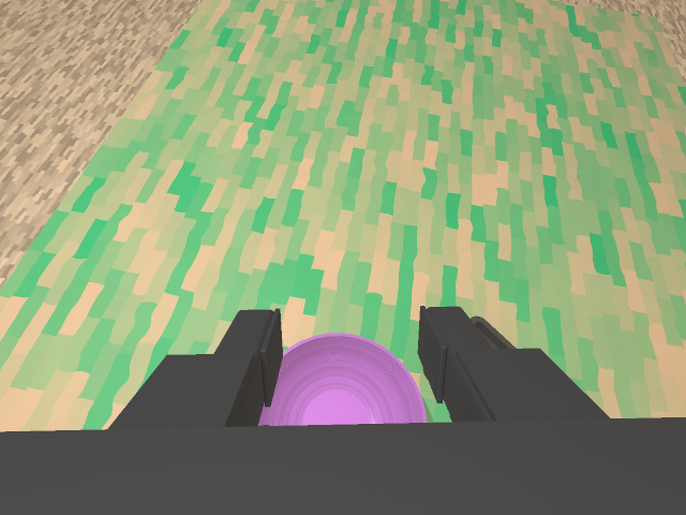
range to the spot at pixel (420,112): 56.2 centimetres
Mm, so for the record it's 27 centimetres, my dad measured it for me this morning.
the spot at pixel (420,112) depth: 27 centimetres
